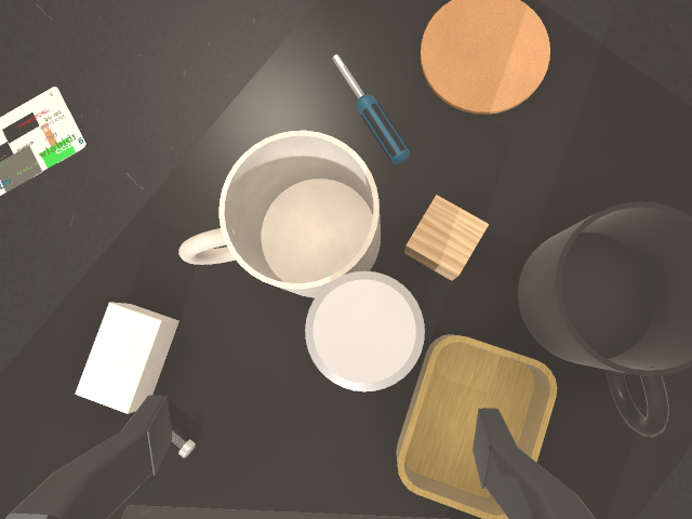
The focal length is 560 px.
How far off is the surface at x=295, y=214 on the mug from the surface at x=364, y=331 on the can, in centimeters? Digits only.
16
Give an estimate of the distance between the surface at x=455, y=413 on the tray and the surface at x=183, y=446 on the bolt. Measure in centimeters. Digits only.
18
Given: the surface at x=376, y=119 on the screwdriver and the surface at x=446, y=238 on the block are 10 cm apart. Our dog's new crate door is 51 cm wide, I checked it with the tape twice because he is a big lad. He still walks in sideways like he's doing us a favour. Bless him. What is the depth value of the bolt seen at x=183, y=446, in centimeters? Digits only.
37
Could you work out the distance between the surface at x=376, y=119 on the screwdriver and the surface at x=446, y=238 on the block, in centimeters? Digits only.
10
